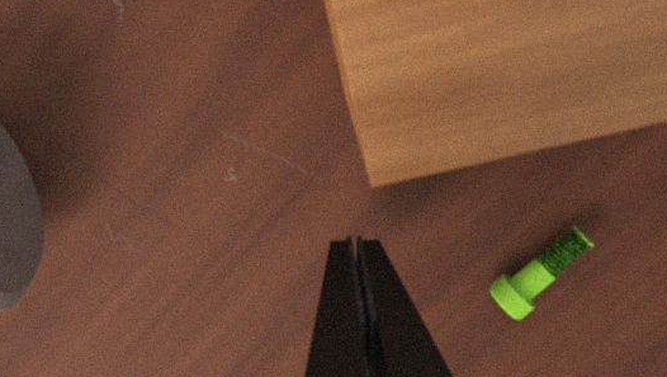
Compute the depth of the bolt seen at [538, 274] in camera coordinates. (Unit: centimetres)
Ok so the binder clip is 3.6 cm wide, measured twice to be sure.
14.9
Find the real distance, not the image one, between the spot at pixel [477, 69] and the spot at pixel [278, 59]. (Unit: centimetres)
5.7
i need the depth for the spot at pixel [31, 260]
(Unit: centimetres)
13.1
